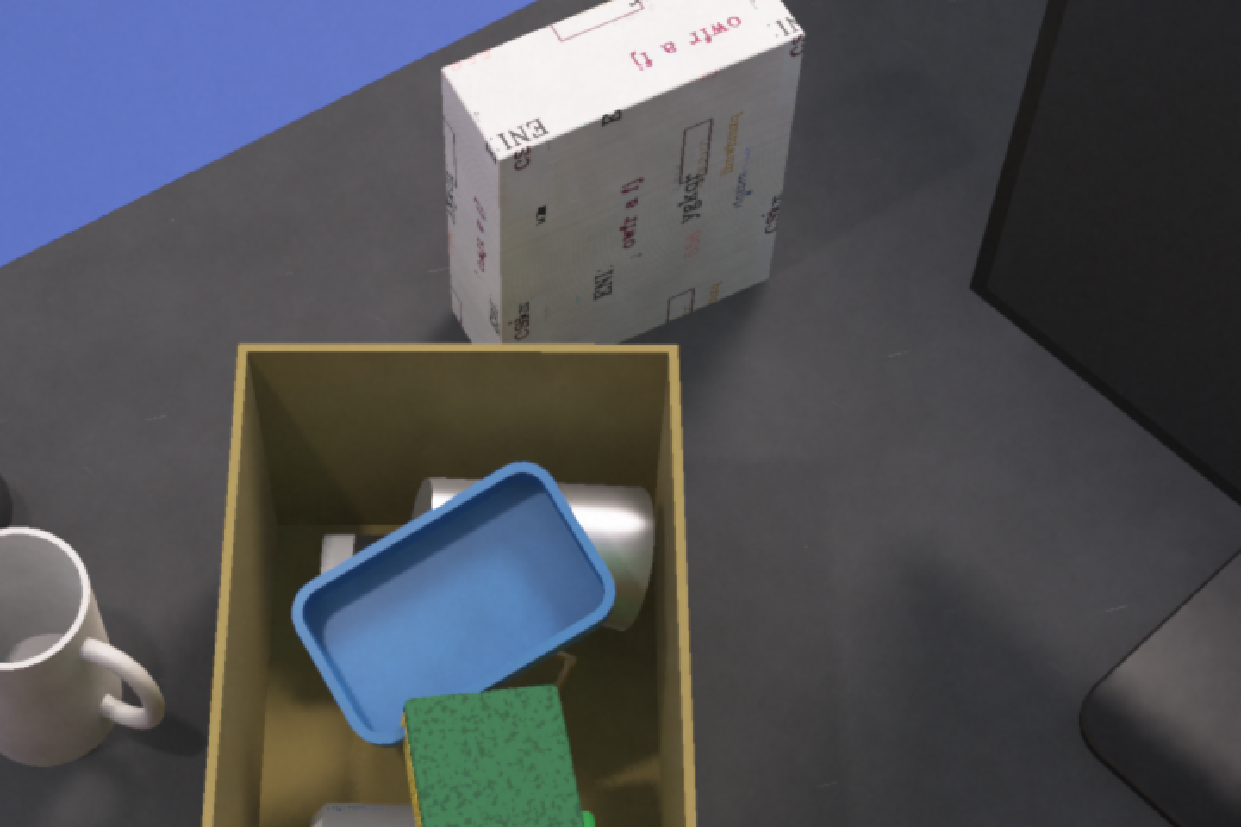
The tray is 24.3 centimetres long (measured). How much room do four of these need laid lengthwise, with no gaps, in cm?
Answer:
Going by the figure you gave, it's 97.2 centimetres.
